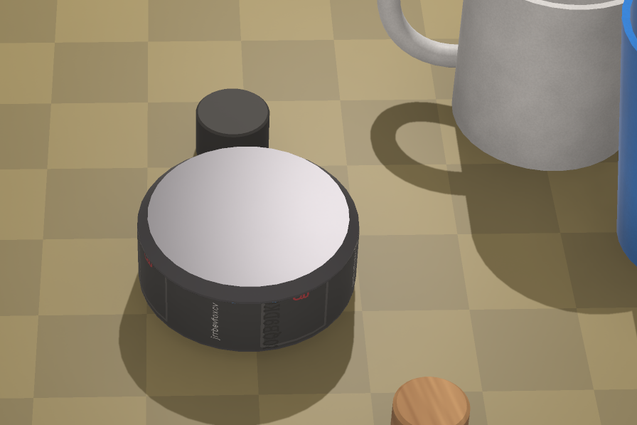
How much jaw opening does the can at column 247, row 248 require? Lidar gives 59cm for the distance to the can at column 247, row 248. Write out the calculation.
Distance: about 59.0 cm (your figure)
Edge pixels: (138, 249), (357, 249)
Apparent size = 357 - 138 = 219 px
Focal length: about 1980 px
True size = distance * apparent size / focal length = 59.0 * 219 / 1980 = 6.5 cm
